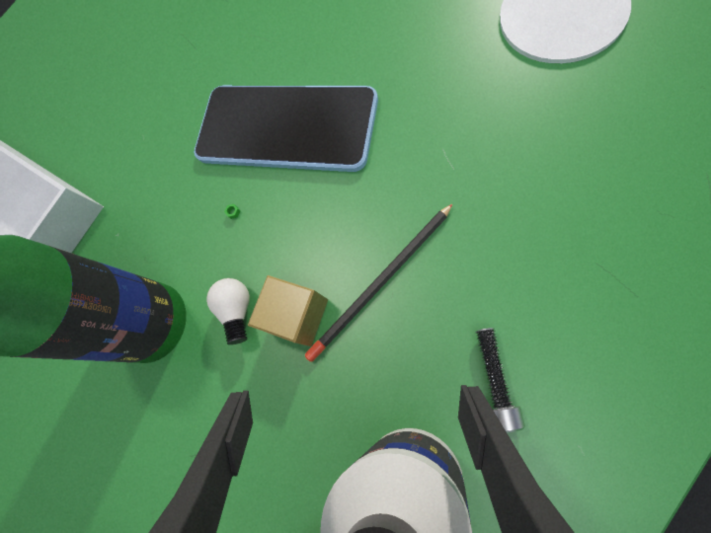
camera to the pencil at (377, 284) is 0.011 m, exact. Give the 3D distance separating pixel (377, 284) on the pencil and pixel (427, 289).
About 0.032 m, straight-line.
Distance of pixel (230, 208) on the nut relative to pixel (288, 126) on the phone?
Looks like 0.077 m.
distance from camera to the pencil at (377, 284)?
Roughly 0.267 m. The 0.011 m figure must have the wrong number or unit.
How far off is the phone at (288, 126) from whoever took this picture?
That's 0.313 m.
